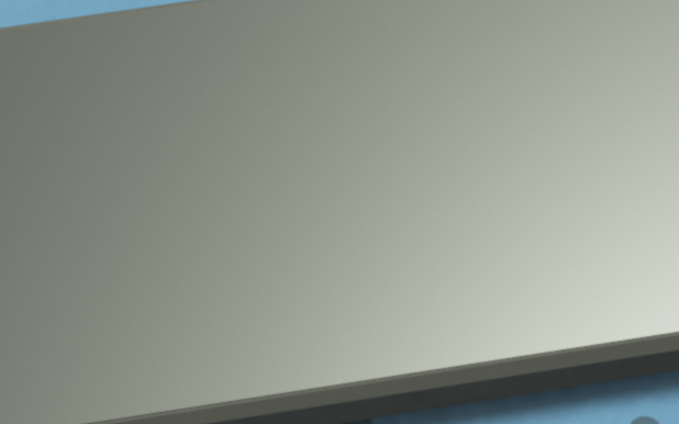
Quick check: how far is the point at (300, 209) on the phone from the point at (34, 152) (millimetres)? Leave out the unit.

40

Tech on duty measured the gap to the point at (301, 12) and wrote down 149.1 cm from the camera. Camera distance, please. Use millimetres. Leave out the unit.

1491

